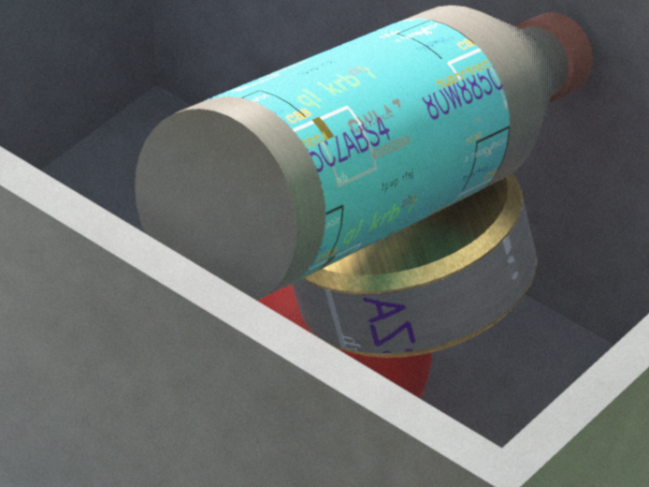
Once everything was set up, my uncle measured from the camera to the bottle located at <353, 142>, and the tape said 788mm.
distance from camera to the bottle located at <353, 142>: 788mm
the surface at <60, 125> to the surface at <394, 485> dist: 343mm
